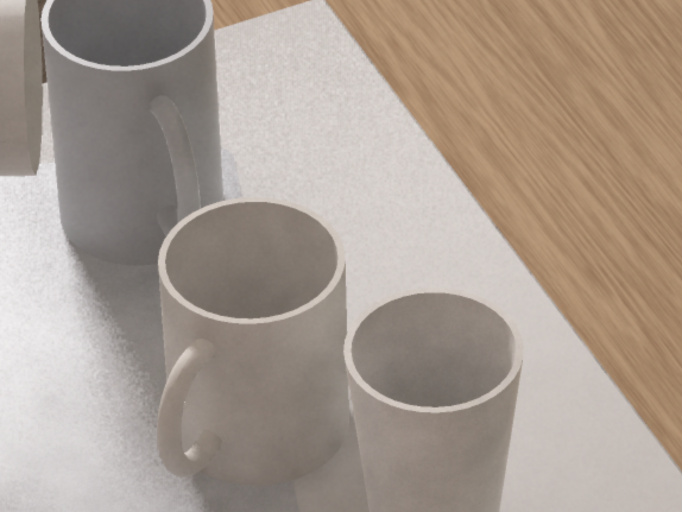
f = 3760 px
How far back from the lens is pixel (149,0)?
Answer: 1.69 m
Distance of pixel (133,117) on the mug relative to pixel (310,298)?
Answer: 0.11 m
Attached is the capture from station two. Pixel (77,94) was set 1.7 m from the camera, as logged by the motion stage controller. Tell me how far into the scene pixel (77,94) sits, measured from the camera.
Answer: 1.7 m
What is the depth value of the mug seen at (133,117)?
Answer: 1.7 m
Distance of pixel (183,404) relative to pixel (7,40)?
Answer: 0.18 m
